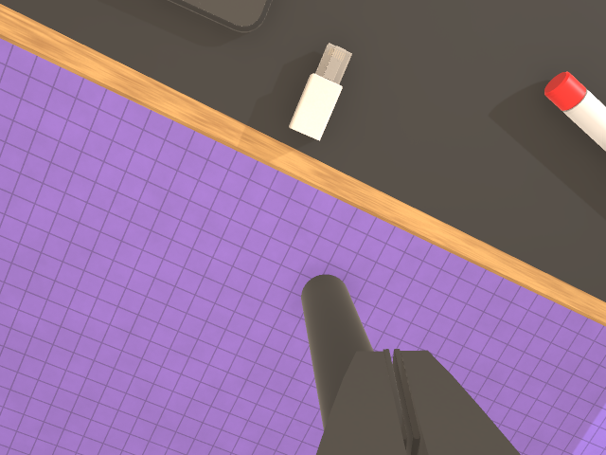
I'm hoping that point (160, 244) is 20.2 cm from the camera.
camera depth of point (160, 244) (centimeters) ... 96.7
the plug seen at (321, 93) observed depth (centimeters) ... 24.3
